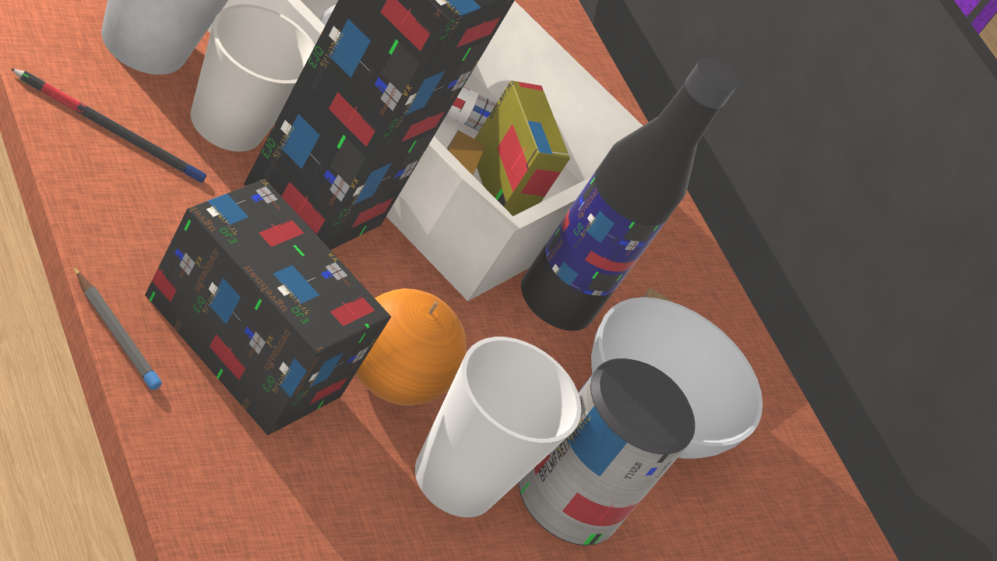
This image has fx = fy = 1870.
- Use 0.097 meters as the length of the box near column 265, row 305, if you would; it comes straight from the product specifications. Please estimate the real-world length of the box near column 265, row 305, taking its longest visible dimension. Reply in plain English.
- It's 0.097 meters long.
